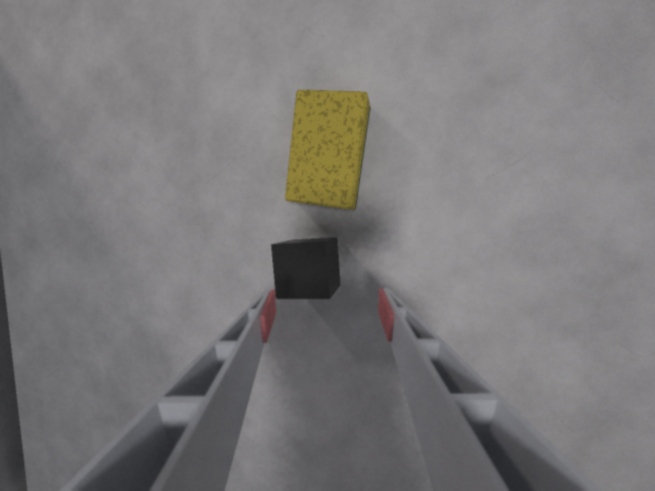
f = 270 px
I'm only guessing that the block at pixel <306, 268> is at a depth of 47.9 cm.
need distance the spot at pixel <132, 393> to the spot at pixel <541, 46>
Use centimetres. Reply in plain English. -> I'd say 56.9 cm.
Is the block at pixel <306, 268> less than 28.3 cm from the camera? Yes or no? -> Yes
